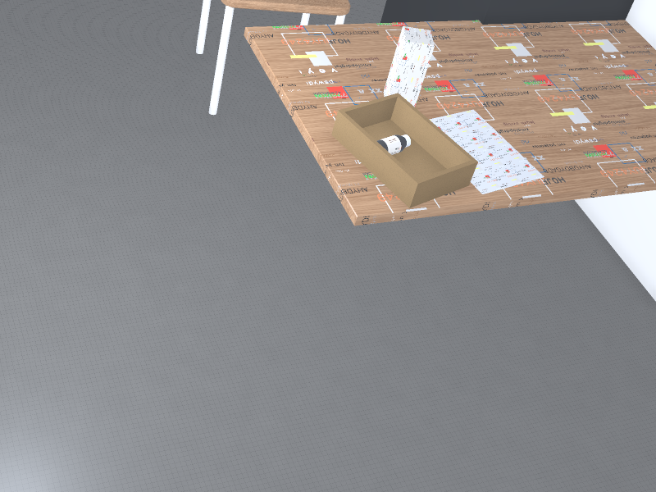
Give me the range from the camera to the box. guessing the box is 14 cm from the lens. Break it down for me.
True span ≈ 17.6 cm
Opposite edges: (401, 95), (420, 28)
Span in the image = sqrt((420 - 401)^2 + (95 - 28)^2) = 70 px
Focal length ≈ 1030 px
Depth = focal length * true span / span in the image = 1030 * 17.6 / 70 = 259.0 cm
